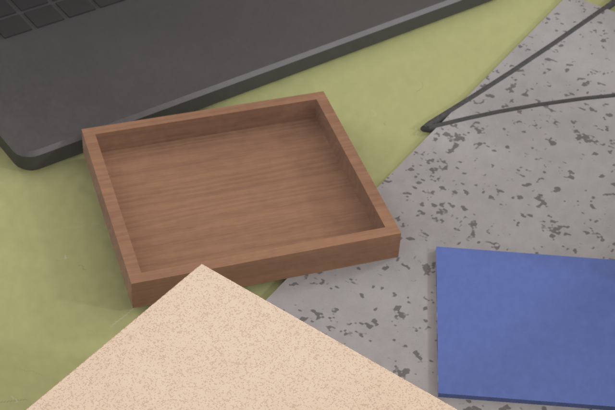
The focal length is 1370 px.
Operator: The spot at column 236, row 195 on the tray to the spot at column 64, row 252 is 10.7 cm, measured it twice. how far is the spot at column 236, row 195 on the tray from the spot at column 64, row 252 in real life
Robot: Taking depth into account, the spot at column 236, row 195 on the tray and the spot at column 64, row 252 are 10.7 cm apart.
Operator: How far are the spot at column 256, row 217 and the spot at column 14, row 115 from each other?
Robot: The straight-line distance between the spot at column 256, row 217 and the spot at column 14, row 115 is 17 cm.
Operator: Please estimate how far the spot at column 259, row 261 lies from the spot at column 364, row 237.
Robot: The distance from the spot at column 259, row 261 to the spot at column 364, row 237 is 6.2 cm.
